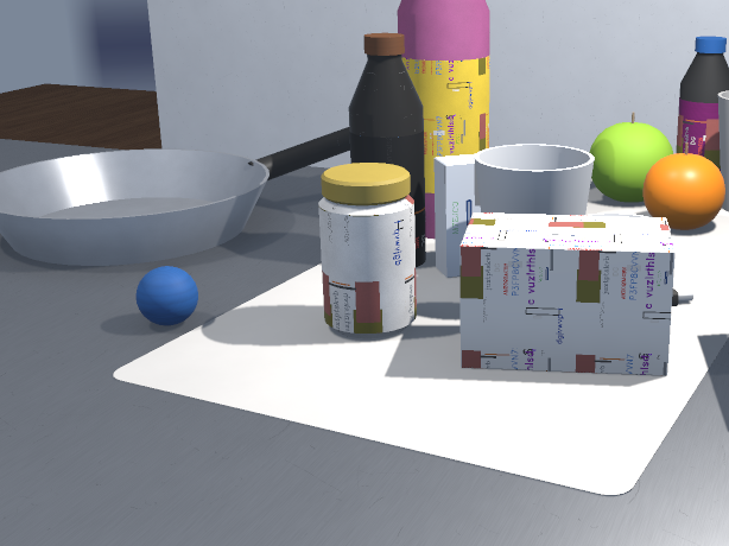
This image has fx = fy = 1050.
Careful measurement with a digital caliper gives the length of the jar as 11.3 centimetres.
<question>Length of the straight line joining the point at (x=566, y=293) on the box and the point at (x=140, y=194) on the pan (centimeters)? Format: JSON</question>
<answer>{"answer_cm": 54.1}</answer>
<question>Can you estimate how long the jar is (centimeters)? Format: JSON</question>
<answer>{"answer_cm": 11.3}</answer>
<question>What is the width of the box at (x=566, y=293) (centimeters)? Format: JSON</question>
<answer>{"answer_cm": 12.5}</answer>
